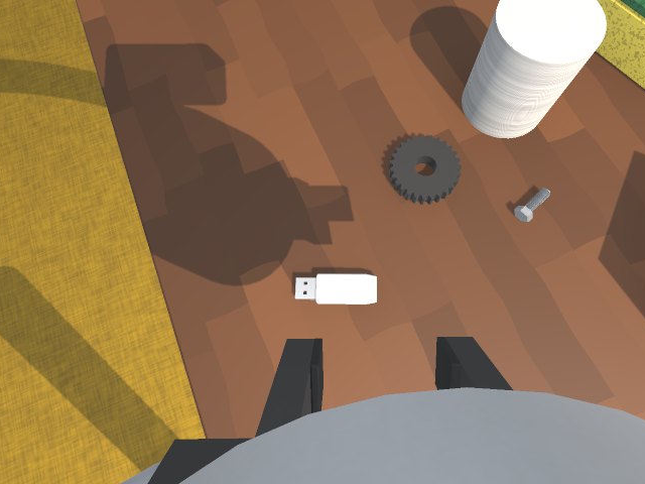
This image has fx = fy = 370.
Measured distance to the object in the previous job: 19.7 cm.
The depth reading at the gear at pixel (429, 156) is 22.4 cm.
